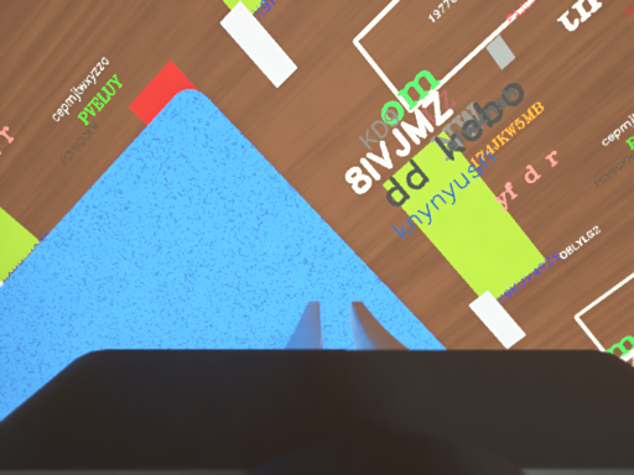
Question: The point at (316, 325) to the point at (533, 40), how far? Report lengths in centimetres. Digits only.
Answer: 20.1

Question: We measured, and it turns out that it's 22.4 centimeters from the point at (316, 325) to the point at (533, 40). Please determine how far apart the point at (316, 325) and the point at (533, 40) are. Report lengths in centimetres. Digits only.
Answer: 22.4

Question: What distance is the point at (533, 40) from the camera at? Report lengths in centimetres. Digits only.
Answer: 21.8

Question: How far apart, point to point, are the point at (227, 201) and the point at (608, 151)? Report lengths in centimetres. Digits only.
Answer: 26.2

